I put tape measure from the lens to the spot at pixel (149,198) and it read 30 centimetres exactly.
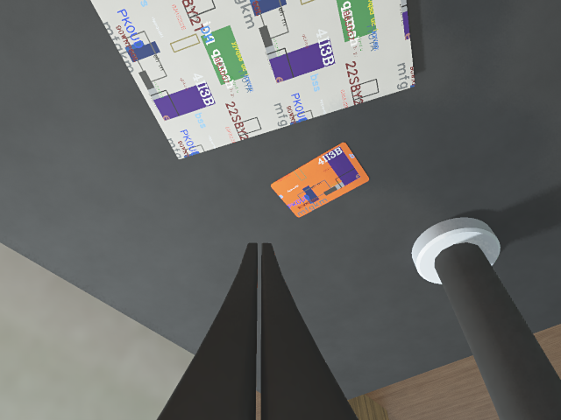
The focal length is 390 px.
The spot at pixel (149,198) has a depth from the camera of 30 centimetres.
